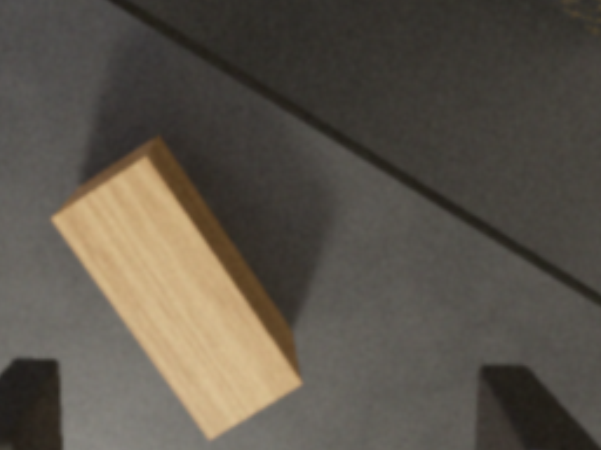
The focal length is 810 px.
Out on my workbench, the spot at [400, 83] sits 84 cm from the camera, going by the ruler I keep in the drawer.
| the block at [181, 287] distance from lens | 20 cm |
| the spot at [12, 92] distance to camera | 21.6 cm |
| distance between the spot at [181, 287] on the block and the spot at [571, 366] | 12.2 cm |
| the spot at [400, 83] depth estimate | 84 cm |
